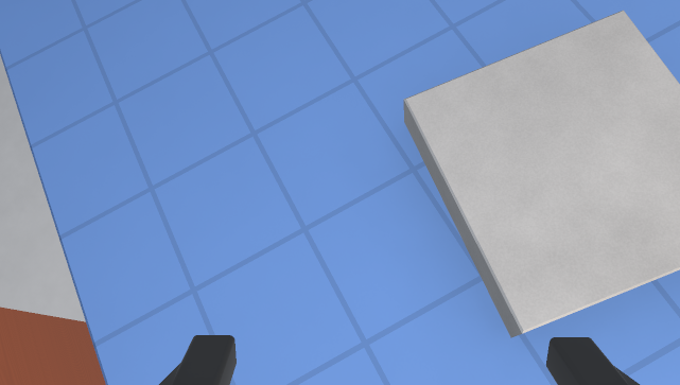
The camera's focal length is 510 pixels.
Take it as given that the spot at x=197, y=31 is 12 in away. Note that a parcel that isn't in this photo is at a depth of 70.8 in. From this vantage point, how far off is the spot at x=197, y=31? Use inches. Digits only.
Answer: 12
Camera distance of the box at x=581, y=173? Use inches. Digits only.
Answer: 8.7
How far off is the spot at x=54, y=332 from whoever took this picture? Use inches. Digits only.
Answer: 32.3
